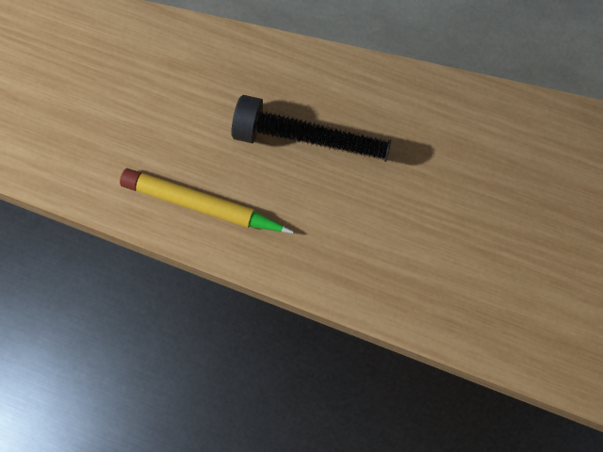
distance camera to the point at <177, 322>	1.435 meters
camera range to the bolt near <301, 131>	0.615 meters
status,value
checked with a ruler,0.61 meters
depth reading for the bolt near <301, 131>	0.61 meters
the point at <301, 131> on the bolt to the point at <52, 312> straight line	0.922 meters
